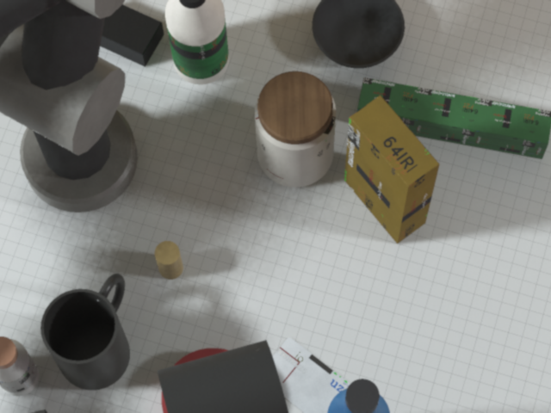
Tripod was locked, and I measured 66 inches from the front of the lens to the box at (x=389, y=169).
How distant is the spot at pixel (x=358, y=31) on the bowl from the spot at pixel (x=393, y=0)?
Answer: 2.4 inches
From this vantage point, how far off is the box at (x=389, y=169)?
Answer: 66 inches, as you mentioned.
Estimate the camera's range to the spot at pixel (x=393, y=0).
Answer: 75.4 inches.
